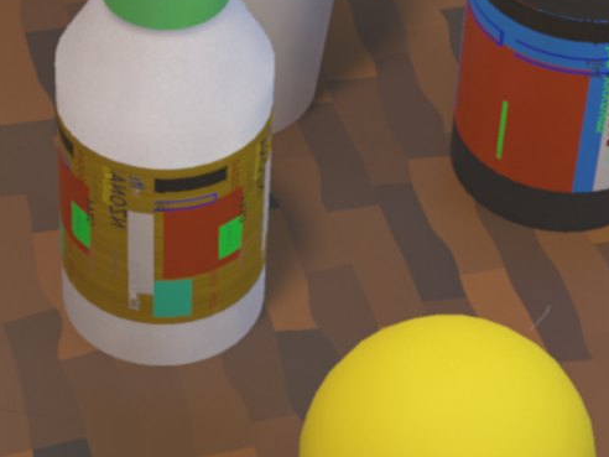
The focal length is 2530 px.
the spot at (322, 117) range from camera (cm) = 70
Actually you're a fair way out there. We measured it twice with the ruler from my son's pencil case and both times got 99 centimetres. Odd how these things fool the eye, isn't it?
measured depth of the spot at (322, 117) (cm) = 99
